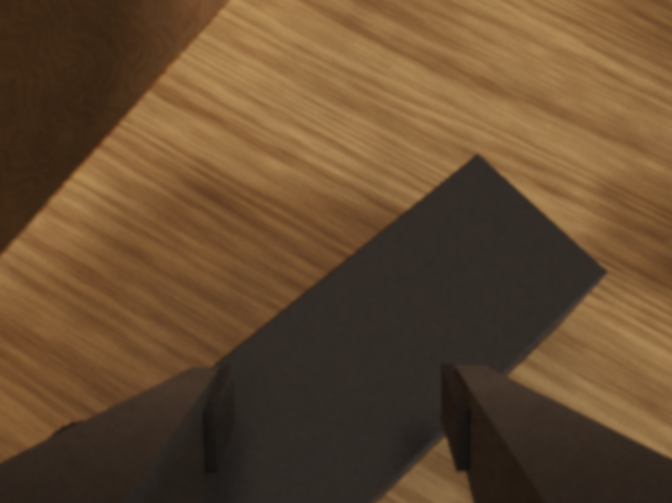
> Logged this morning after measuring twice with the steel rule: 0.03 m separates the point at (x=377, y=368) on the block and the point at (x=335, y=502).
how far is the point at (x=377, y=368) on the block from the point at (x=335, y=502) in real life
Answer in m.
0.03 m
